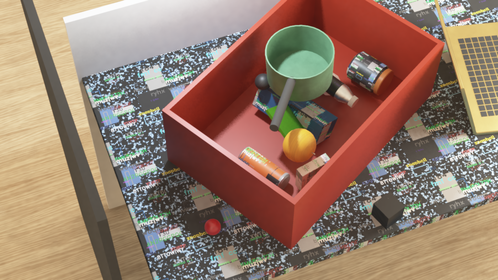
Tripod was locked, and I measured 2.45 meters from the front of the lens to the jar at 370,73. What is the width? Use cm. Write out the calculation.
Distance from the camera ≈ 245.0 cm (as stated)
Edges: (361, 86), (378, 60)
Size in pixels = √((378 - 361)² + (86 - 60)²) = 31 px
Focal length ≈ 980 px
Actual size = distance from the camera × size in pixels / focal length = 245.0 × 31 / 980 = 7.8 cm
